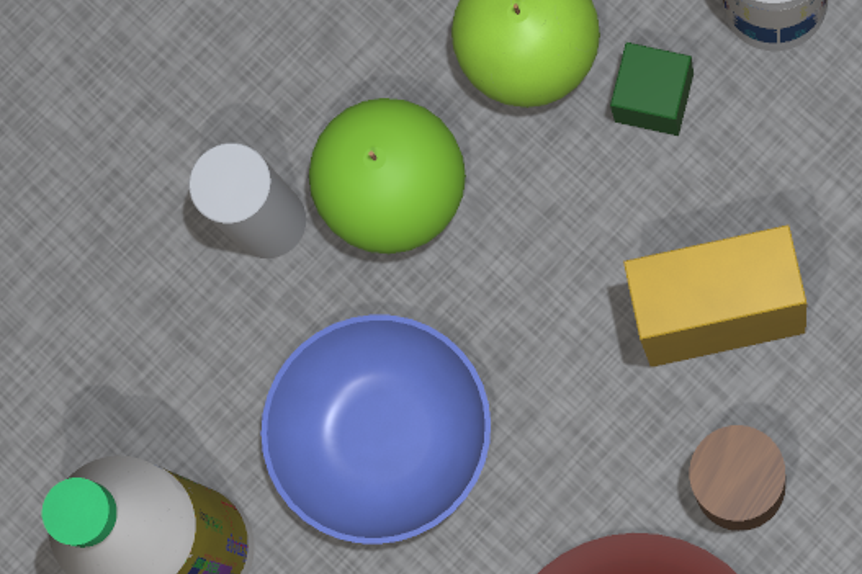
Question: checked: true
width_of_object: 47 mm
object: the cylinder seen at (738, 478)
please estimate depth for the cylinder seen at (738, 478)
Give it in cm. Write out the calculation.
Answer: Real size = 4.7 cm, as given
Opposite edges: (691, 478), (784, 478)
Apparent size = 784 - 691 = 93 px
Focal length: about 2300 px
Depth = focal length * real size / apparent size = 2300 * 4.7 / 93 = 116.2 cm
